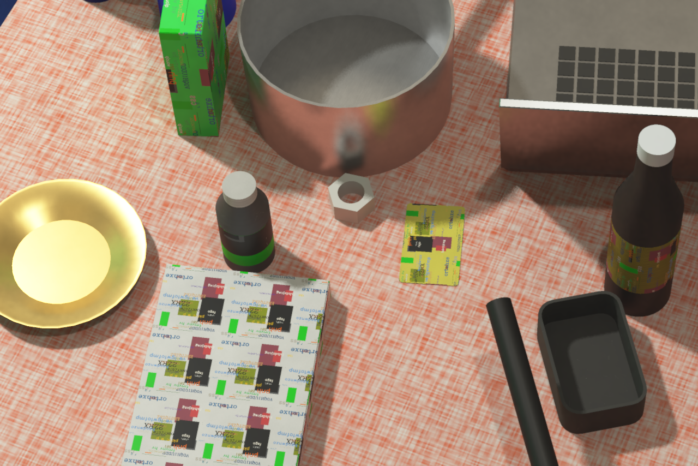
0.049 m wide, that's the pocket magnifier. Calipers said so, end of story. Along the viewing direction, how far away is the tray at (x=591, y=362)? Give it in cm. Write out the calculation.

True size ≈ 8.0 cm
Edges: (546, 374), (635, 350)
Size in the image = sqrt((635 - 546)^2 + (374 - 350)^2) = 92 px
Focal length ≈ 2160 px
Distance = focal length * true size / size in the image = 2160 * 8.0 / 92 = 187.8 cm
